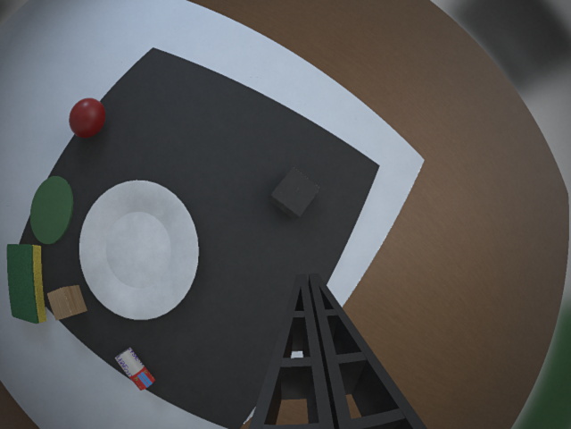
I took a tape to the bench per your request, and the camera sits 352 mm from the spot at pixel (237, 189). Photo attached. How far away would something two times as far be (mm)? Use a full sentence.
That would be 704 mm.

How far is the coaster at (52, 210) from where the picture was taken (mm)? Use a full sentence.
The coaster at (52, 210) has a depth from the camera of 273 mm.

